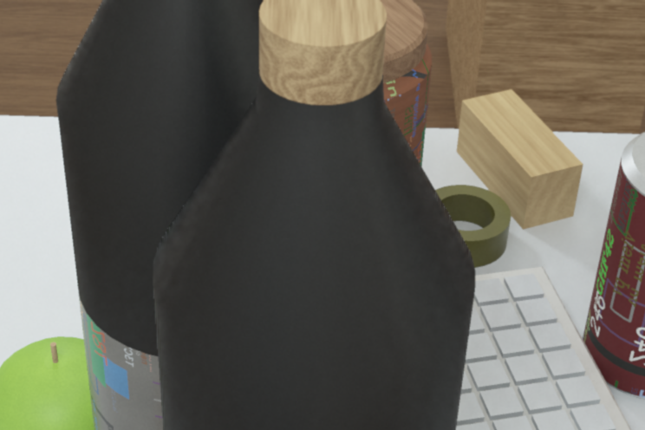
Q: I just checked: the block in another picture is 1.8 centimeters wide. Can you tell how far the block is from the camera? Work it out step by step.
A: Real span ≈ 4.9 cm
Endpoints: (485, 186), (550, 130)
Span in pixels = sqrt((550 - 485)^2 + (186 - 130)^2) = 86 px
Focal length ≈ 1360 px
Distance = focal length * real span / span in pixels = 1360 * 4.9 / 86 = 77.5 cm
